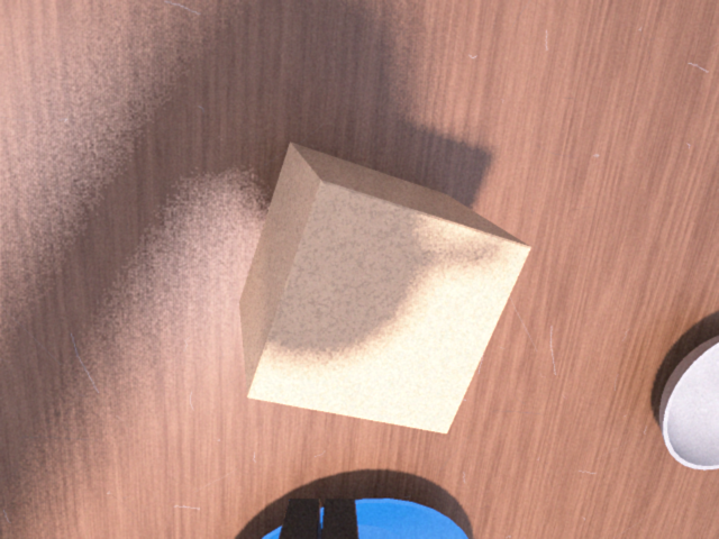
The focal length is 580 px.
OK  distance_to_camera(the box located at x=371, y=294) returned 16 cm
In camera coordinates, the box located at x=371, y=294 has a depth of 16 cm.
